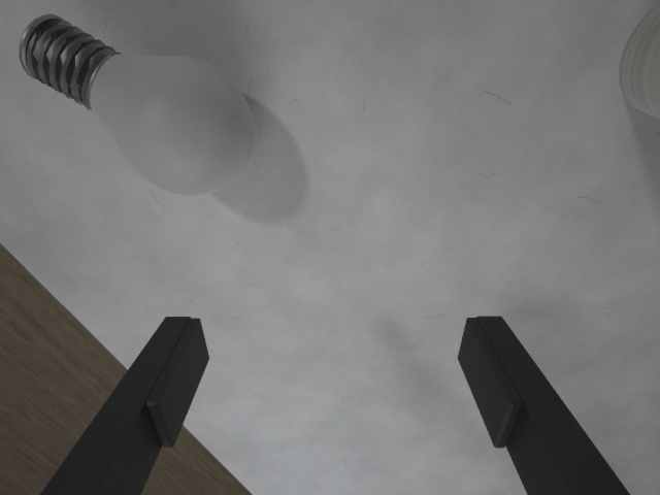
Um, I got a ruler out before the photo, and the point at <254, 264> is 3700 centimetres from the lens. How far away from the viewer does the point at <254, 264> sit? That 3700 centimetres doesn't fit this picture. I'd estimate 21 centimetres.
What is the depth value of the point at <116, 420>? Maybe 6.3 centimetres.
